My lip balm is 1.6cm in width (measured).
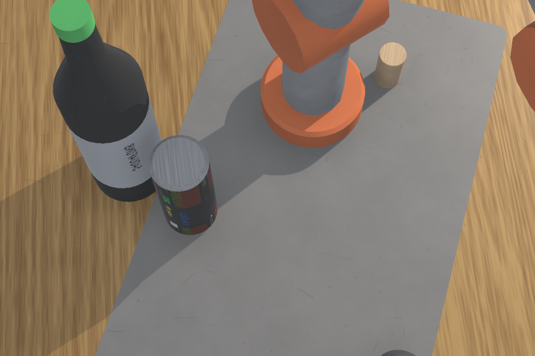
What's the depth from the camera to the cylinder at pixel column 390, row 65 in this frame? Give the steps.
Real span ≈ 2.7 cm
Edge pixels: (376, 61), (402, 68)
Span in the image = √((402 - 376)² + (68 - 61)²) = 27 px
Focal length ≈ 910 px
Depth = focal length × real span / span in the image = 910 × 2.7 / 27 = 91.0 cm
